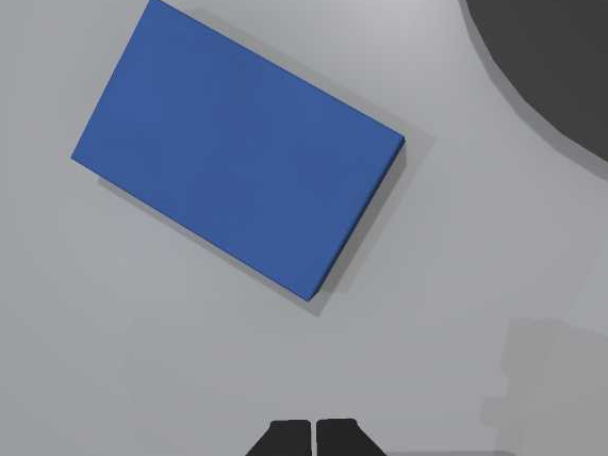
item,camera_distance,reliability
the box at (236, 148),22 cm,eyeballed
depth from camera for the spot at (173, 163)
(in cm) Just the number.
24.6
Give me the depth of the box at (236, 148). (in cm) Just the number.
24.1
